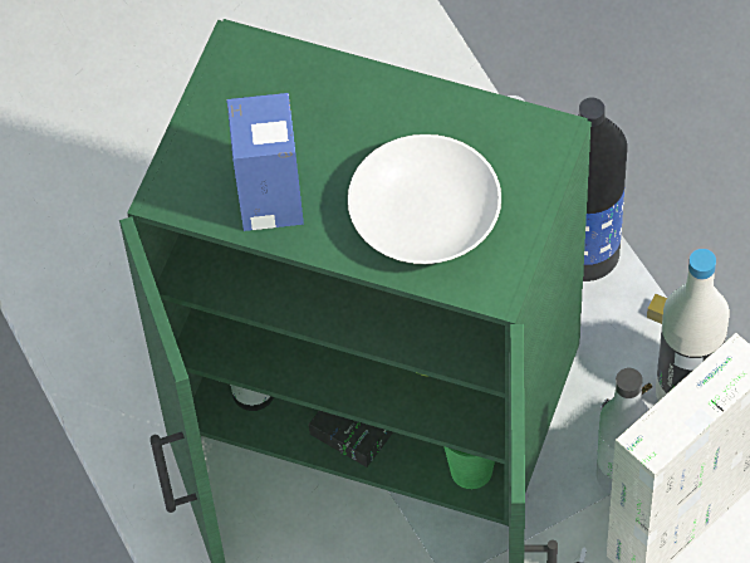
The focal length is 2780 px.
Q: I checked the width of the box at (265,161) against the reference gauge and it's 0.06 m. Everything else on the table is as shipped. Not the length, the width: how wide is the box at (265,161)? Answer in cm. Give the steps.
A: Actual span ≈ 6.0 cm (given)
No estimate is needed, so the answer is 6.0 cm.
